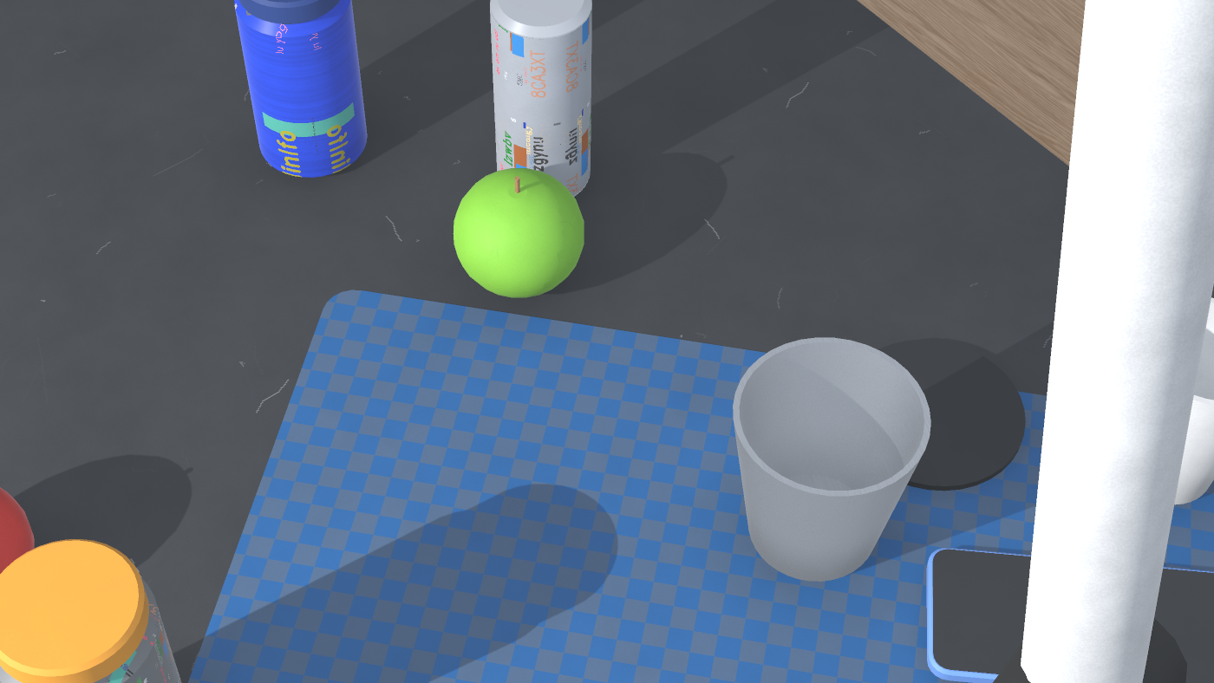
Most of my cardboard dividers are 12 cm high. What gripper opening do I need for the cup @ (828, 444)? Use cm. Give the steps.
Depth ≈ 90.2 cm
Edge pixels: (732, 410), (899, 497)
Span in pixels = √((899 - 732)² + (497 - 410)²) = 188 px
Focal length ≈ 1970 px
True span = depth · span in pixels / focal length = 90.2 · 188 / 1970 = 8.6 cm
